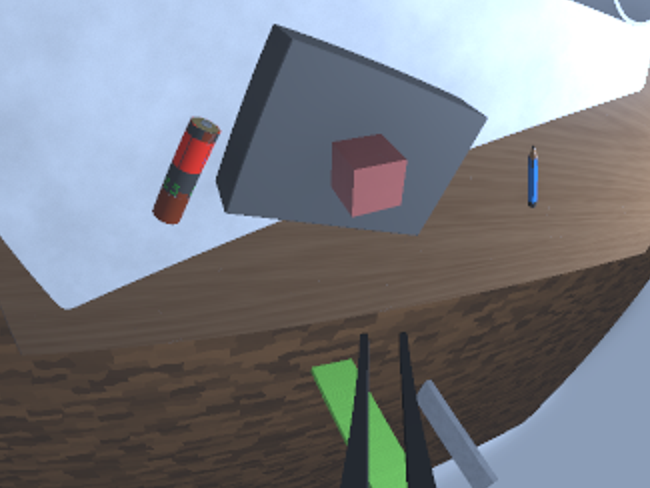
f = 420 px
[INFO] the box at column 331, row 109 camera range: 24 cm.
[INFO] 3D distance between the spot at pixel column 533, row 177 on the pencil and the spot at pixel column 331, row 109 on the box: 28 cm.
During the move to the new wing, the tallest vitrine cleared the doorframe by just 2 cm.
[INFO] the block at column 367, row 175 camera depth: 24 cm.
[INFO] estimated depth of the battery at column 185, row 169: 25 cm.
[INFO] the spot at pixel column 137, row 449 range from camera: 179 cm.
